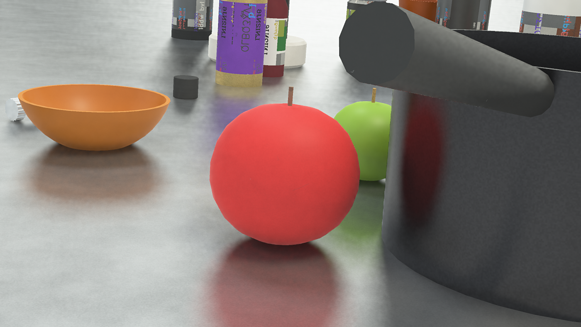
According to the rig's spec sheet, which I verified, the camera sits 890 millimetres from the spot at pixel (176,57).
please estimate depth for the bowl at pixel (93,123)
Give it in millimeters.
~456 mm

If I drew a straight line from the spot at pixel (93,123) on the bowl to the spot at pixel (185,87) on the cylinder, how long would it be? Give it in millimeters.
~205 mm

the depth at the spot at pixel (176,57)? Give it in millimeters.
890 mm

